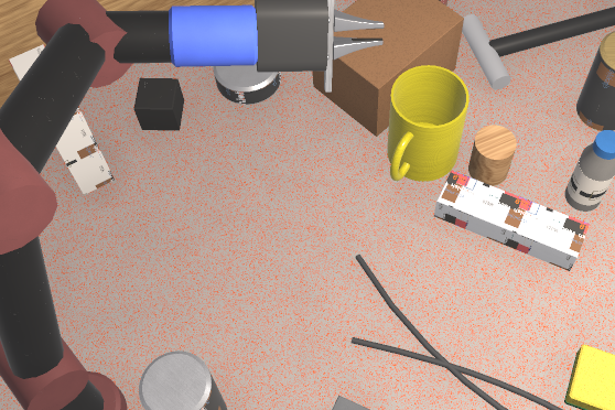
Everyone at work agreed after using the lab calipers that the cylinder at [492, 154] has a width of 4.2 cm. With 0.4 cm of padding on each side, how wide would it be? 5 cm
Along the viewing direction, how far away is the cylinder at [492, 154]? 86.4 cm
